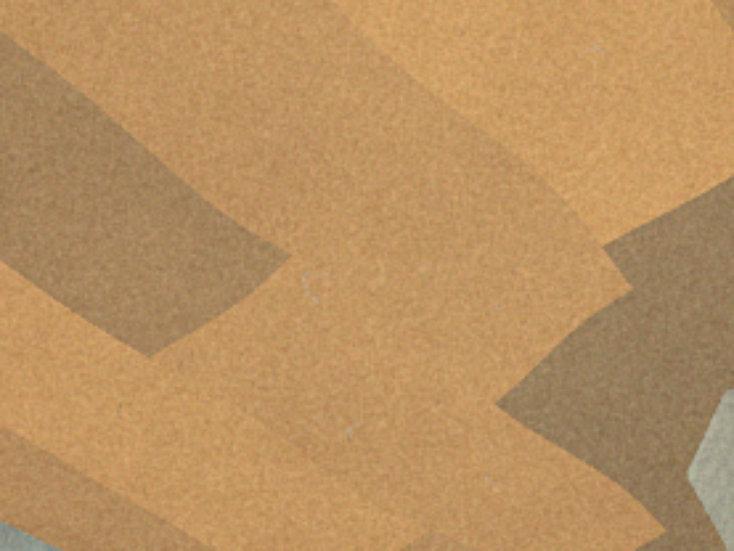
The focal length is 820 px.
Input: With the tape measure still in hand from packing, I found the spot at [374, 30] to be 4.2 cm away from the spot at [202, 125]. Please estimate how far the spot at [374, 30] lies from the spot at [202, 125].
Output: 4.2 cm
